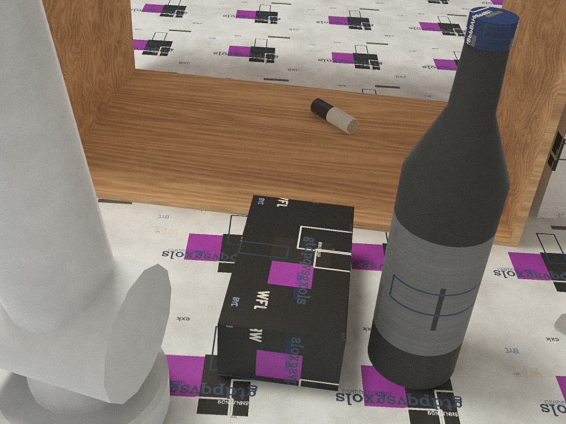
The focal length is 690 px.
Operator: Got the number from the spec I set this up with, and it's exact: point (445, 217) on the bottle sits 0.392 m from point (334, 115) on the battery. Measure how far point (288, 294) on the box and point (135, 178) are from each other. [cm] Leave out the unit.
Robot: 25.9
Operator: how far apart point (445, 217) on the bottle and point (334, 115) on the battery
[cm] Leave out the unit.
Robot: 39.2
